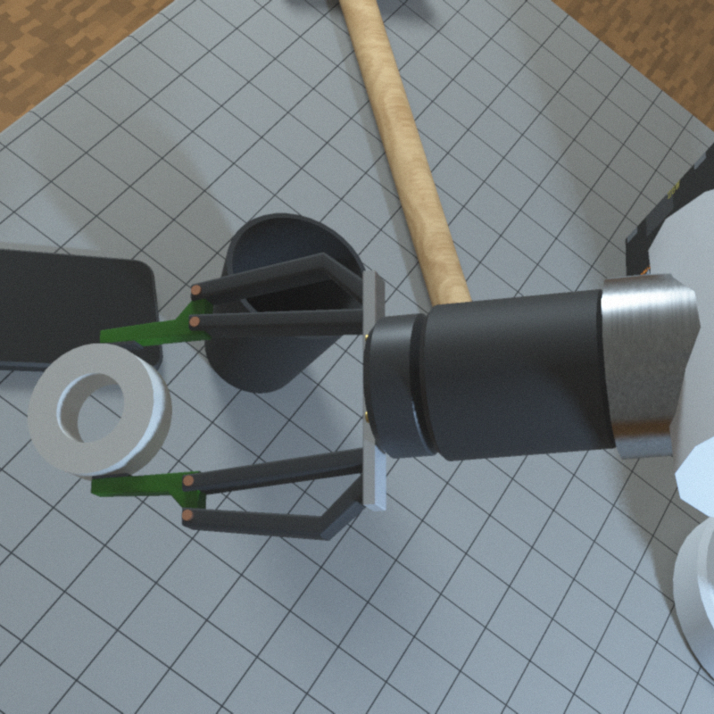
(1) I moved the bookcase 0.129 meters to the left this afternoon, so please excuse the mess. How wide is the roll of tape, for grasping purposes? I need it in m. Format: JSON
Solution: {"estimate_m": 0.063}
